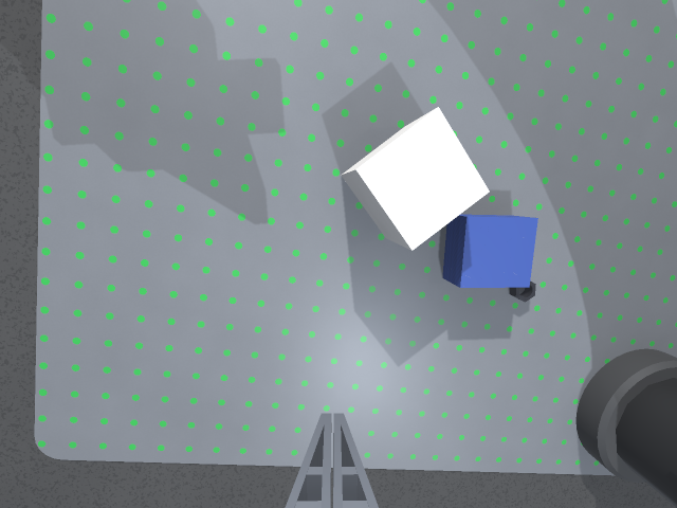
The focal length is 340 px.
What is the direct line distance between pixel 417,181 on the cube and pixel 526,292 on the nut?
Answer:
Approximately 118 mm
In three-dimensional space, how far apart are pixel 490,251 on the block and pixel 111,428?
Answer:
Approximately 233 mm
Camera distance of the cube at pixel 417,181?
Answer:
Approximately 148 mm
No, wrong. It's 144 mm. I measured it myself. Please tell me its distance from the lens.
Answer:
144 mm
